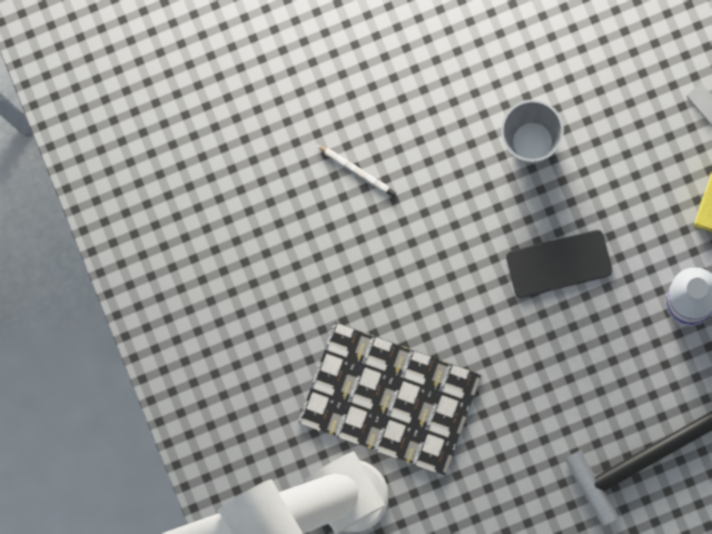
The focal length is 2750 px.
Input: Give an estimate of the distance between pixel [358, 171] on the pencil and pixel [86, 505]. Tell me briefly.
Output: roughly 3.1 ft
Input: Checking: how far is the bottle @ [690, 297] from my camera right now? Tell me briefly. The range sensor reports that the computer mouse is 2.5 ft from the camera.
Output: That's 12.4 ft.
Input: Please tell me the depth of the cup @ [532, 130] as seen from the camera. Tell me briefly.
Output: Its depth is about 13.1 ft.
